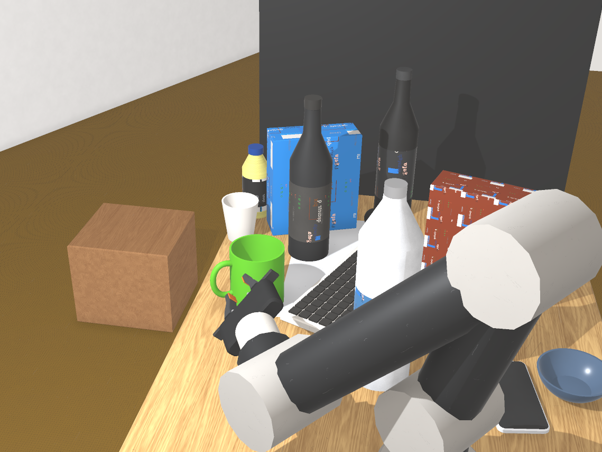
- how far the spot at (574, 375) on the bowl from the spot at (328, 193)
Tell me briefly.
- Around 50.6 centimeters.
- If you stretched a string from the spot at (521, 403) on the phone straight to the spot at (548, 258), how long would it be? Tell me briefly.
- I get 47.4 centimeters.
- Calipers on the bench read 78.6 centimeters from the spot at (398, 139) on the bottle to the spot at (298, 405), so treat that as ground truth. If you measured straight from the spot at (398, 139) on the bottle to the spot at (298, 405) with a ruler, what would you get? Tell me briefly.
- It comes to 78.6 centimeters.
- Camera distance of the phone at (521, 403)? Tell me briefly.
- The depth is 118.3 centimeters.
